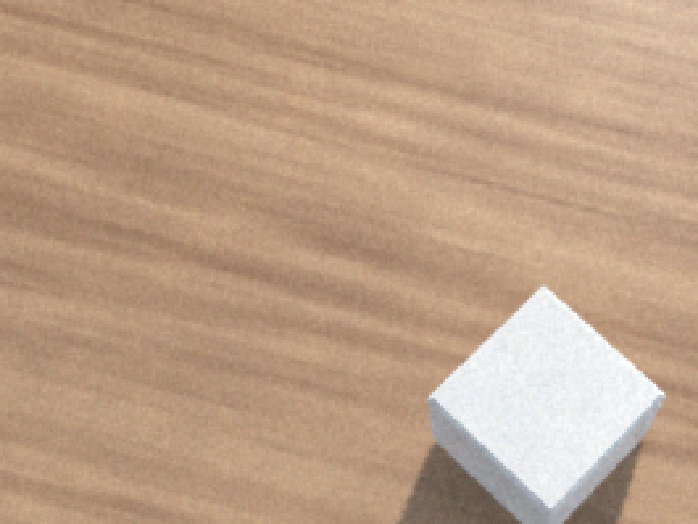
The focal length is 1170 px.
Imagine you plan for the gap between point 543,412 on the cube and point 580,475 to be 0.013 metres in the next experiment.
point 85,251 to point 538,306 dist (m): 0.128
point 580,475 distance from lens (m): 0.252
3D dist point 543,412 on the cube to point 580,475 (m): 0.016
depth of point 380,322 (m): 0.312
